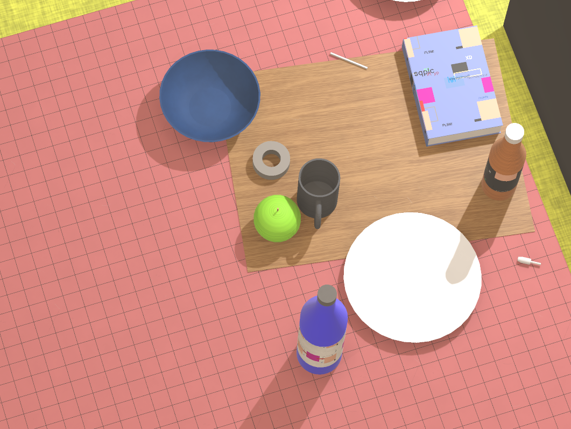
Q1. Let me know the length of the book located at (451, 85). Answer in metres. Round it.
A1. Estimated 0.2 m.

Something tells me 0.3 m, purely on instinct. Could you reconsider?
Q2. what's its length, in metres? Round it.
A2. About 0.2 m, I think.

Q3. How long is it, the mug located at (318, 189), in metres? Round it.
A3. Probably 0.1 m.

